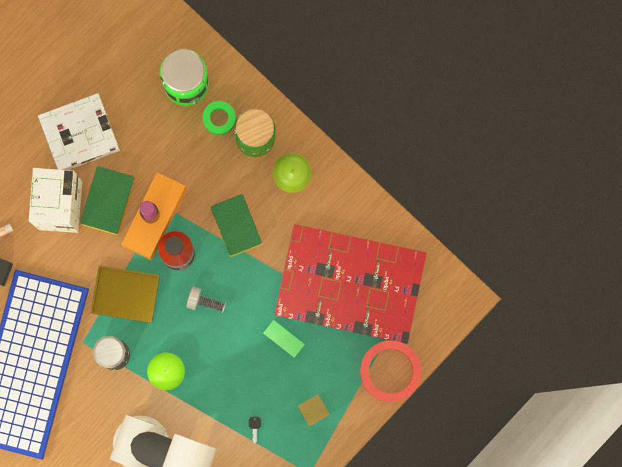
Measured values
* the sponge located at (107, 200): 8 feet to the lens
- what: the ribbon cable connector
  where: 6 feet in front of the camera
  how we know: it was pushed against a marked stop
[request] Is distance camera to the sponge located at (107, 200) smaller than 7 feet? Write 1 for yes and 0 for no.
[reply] 0
